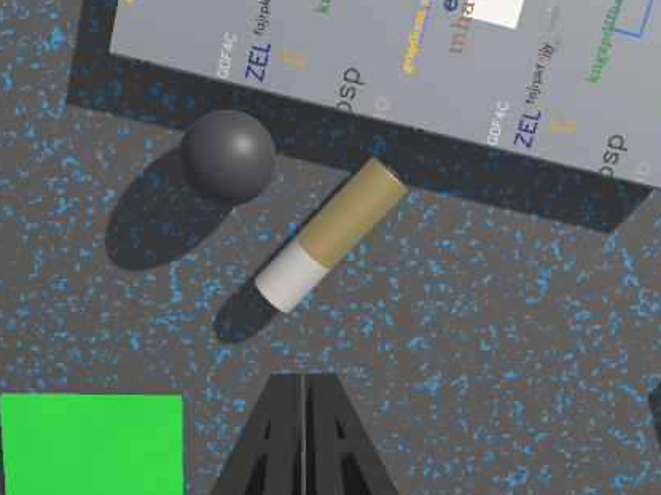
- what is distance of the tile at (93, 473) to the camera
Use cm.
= 28.8
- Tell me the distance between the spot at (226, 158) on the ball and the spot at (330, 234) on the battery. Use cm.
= 4.9
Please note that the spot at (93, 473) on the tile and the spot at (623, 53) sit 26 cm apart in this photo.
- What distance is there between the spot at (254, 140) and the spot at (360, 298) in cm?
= 8.2
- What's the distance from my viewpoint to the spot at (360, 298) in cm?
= 27.5
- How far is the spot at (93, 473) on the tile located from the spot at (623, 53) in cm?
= 26
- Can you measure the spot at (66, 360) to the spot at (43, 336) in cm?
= 1.3
